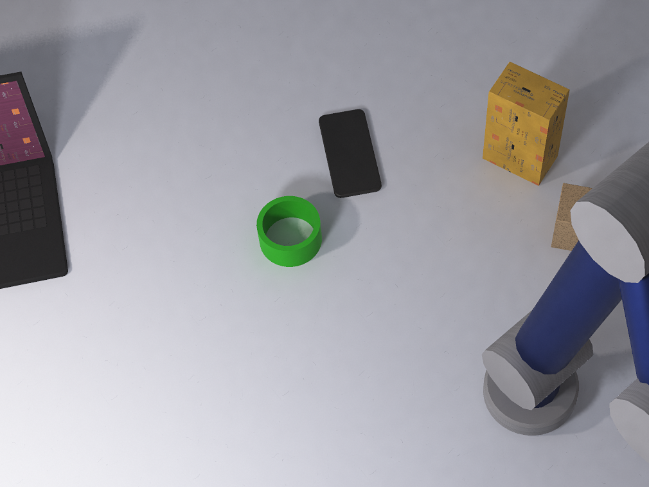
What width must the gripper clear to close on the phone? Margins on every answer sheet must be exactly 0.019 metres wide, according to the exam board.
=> 0.07 metres
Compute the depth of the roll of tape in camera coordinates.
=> 2.07 metres
